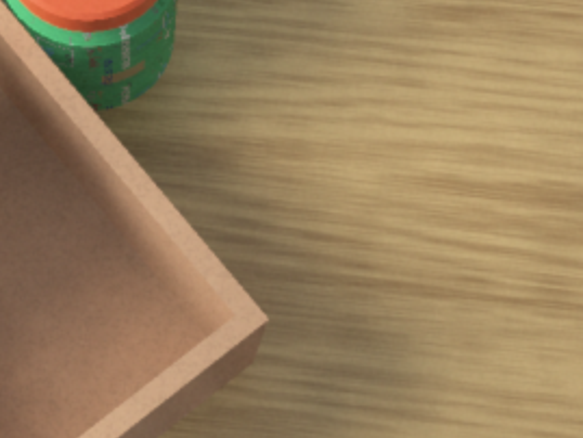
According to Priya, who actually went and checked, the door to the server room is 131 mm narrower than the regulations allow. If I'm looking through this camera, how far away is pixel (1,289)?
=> approximately 661 mm
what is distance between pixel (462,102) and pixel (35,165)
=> approximately 196 mm
